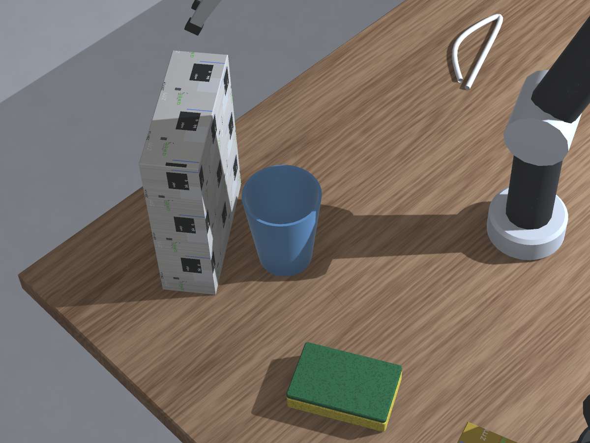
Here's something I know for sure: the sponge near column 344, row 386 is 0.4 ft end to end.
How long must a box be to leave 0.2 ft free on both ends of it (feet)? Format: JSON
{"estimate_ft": 0.8}

